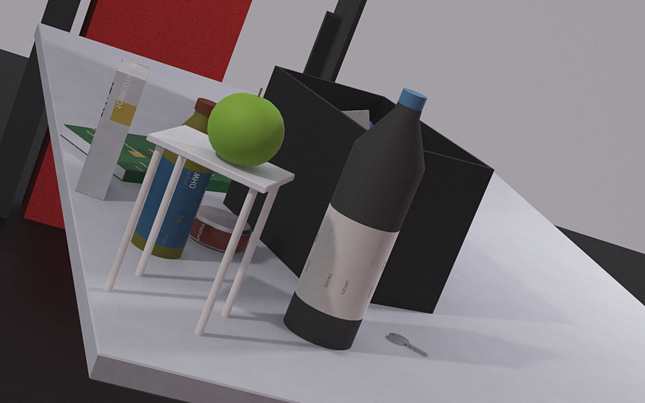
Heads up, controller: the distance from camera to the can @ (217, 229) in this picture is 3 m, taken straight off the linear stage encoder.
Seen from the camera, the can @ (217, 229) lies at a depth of 3 m.
